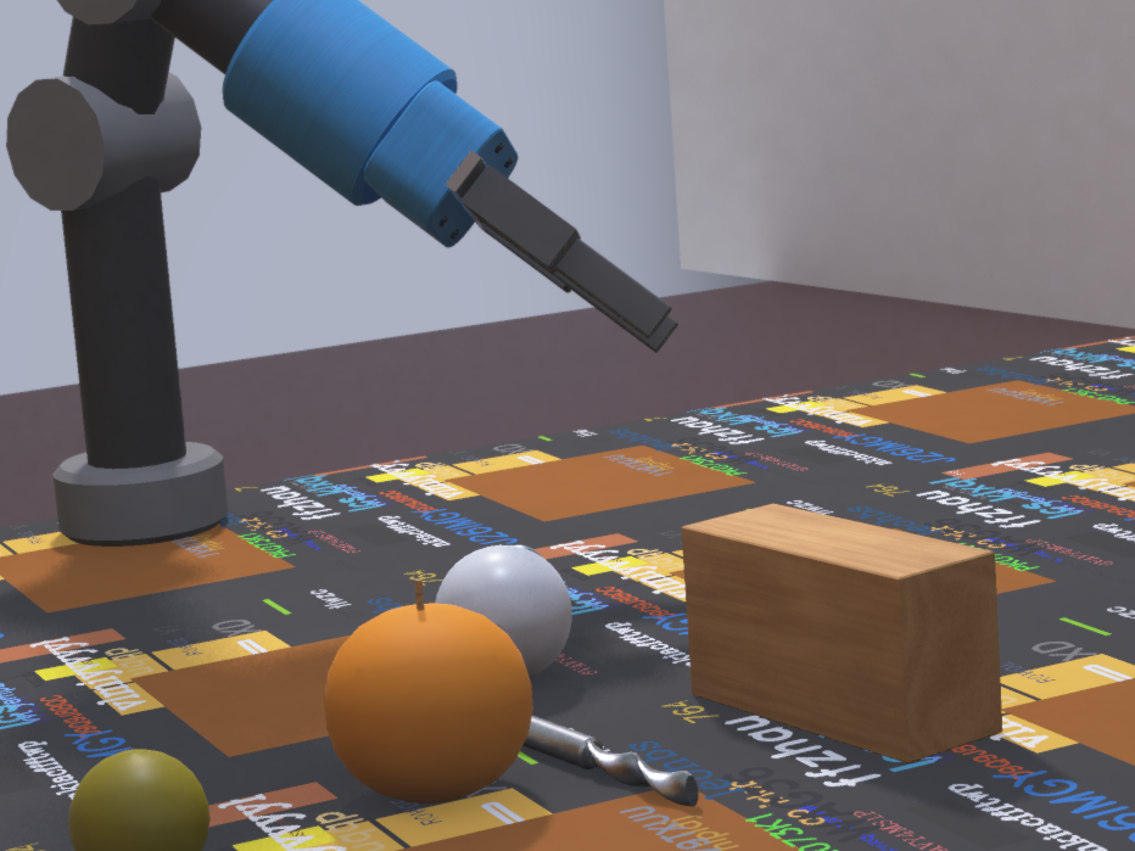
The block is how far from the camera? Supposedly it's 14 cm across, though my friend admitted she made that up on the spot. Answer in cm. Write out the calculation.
Real span ≈ 7.5 cm
Edge pixels: (818, 735), (864, 524)
Span in the image = √((864 − 818)² + (735 − 524)²) = 216 px
Focal length ≈ 2630 px
Distance from the camera = focal length × real span ÷ span in the image = 2630 × 7.5 ÷ 216 = 91.3 cm
